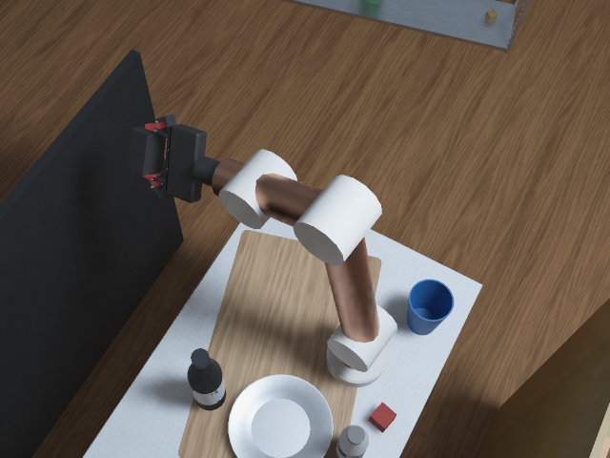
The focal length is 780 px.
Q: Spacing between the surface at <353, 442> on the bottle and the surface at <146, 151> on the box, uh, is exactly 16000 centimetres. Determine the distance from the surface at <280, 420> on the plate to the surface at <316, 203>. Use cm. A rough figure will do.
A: 54 centimetres
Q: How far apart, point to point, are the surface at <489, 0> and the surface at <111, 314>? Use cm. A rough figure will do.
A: 172 centimetres
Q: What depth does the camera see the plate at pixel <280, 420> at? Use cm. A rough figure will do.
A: 147 centimetres
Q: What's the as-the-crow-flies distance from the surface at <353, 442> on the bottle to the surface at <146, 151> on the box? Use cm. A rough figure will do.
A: Roughly 61 centimetres. The 16000 centimetres figure must have the wrong number or unit.
